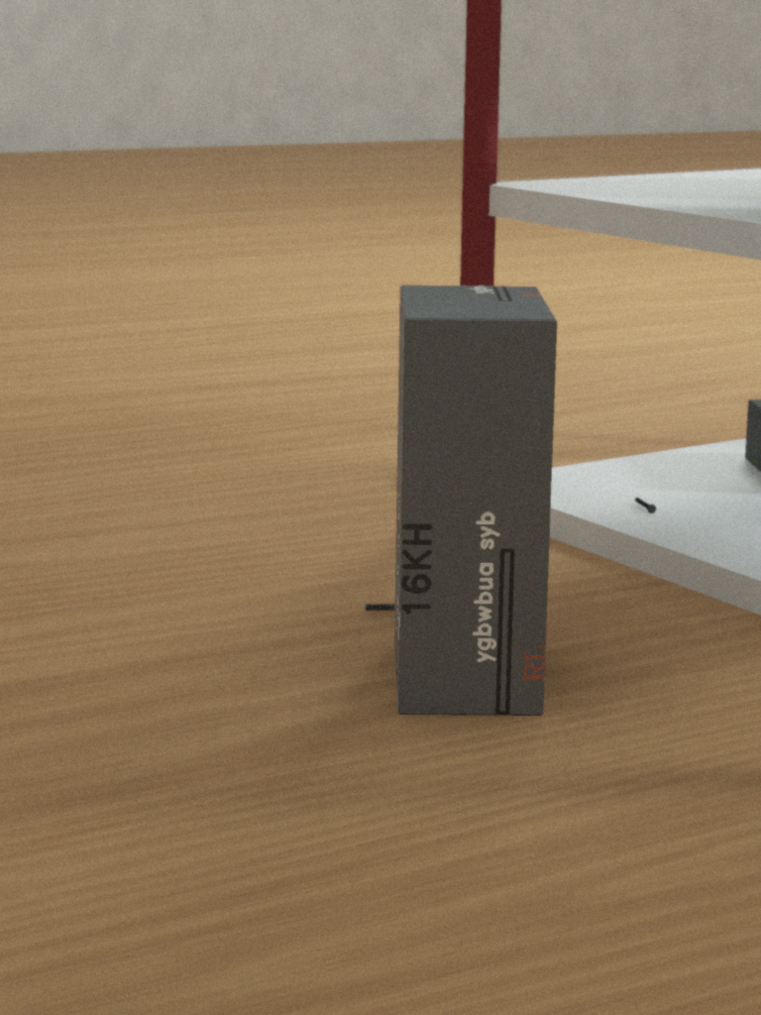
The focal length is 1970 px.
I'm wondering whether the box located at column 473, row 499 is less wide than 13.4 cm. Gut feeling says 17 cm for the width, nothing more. yes
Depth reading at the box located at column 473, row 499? The box located at column 473, row 499 sits about 80.5 cm away.
